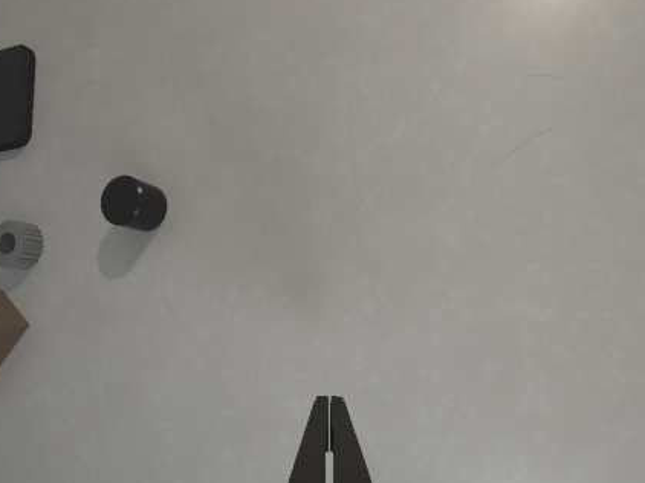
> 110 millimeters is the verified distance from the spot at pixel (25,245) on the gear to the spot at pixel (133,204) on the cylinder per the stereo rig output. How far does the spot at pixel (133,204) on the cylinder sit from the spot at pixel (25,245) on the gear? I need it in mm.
It comes to 110 millimeters.
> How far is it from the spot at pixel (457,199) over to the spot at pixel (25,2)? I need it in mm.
It comes to 397 millimeters.
